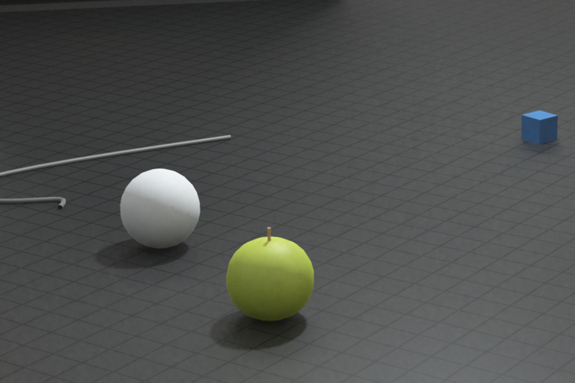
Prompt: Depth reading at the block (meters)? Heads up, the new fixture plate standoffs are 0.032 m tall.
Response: 1.7 m

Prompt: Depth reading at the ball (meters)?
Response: 1.4 m

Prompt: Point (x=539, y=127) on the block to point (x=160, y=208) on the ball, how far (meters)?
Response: 0.5 m

